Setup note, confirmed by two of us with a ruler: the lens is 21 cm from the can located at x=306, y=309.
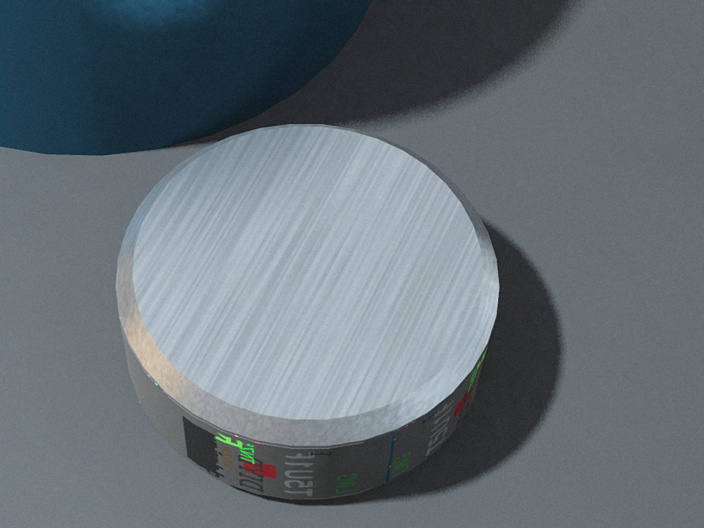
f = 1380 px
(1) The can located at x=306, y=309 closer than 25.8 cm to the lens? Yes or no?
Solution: yes
